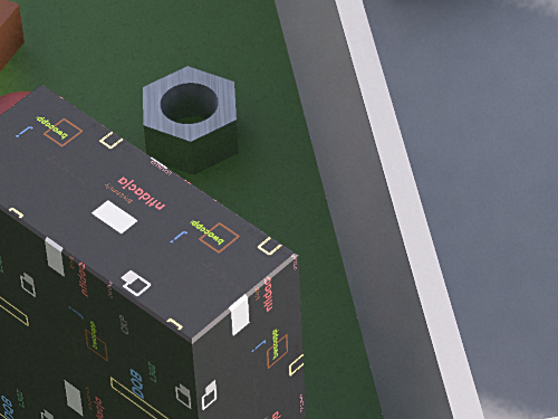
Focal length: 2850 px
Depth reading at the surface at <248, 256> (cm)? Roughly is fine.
73 cm
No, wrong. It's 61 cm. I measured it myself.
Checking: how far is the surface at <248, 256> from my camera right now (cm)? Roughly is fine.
61 cm
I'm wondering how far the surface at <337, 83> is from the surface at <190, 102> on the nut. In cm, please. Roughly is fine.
10 cm
